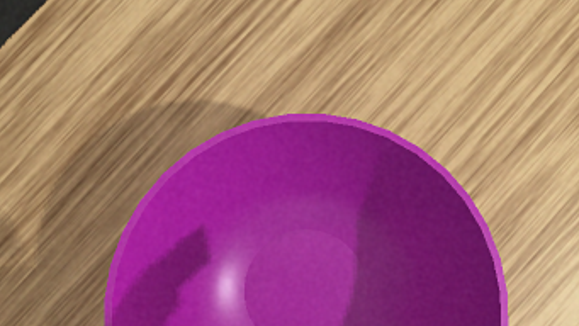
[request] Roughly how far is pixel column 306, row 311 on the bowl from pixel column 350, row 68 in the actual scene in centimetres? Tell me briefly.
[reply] About 13.3 centimetres.
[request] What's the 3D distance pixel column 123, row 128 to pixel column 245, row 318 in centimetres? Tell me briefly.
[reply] 12.1 centimetres or so.
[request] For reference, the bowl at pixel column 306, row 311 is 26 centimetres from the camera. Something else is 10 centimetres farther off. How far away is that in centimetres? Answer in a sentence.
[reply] Going by the figure you gave, it's 36 centimetres.
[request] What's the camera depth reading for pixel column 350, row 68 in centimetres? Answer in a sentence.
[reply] It's 27.8 centimetres away.
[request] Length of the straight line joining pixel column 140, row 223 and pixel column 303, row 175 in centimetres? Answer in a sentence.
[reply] I get 8.3 centimetres.
